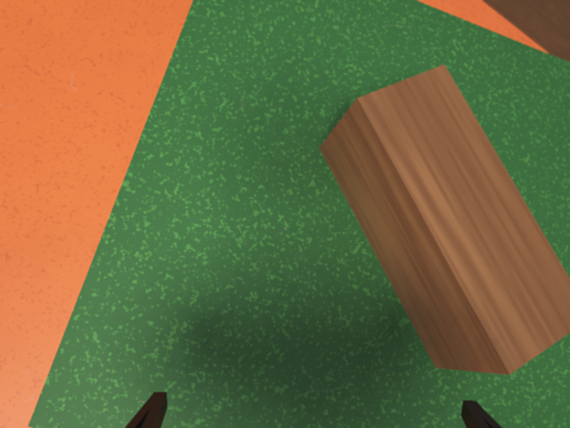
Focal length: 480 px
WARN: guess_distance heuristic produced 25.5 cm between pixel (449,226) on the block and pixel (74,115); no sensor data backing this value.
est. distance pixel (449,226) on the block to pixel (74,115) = 19.1 cm
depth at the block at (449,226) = 20.9 cm
